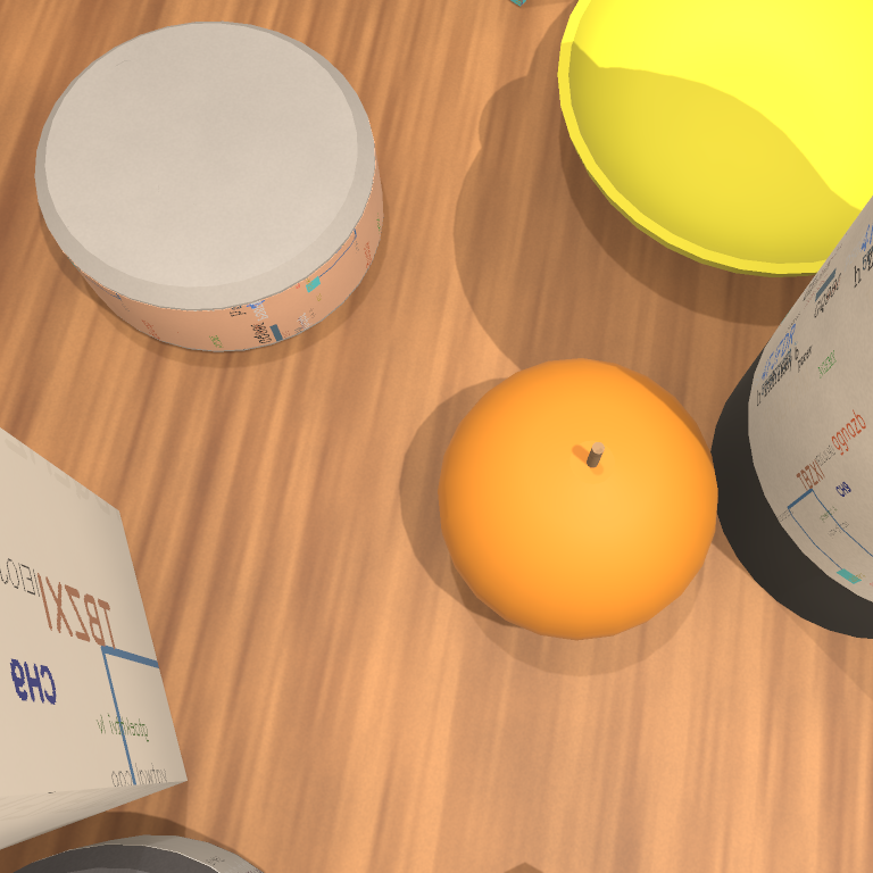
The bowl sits 31 centimetres from the camera.
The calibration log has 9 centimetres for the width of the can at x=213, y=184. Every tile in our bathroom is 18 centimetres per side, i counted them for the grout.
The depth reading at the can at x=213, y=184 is 27 centimetres.
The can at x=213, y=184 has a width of 9 centimetres.
